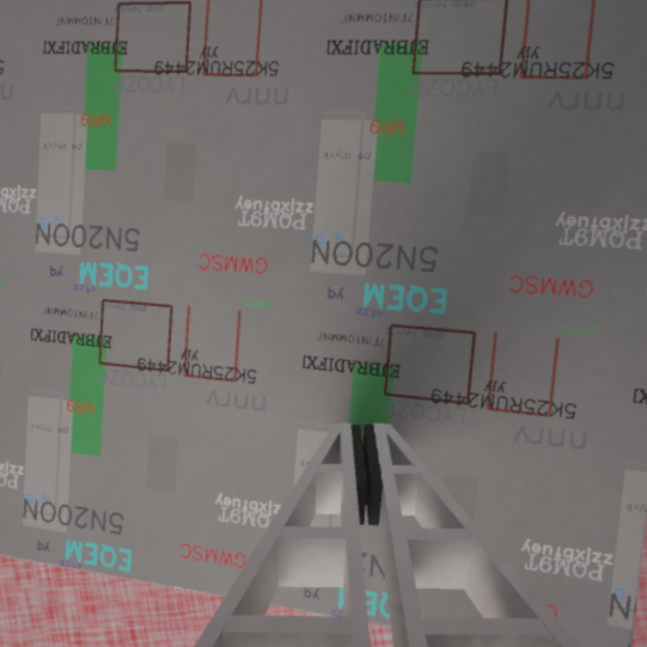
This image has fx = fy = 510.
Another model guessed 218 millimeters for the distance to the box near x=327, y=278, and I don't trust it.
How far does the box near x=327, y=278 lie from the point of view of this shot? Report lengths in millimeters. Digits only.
117
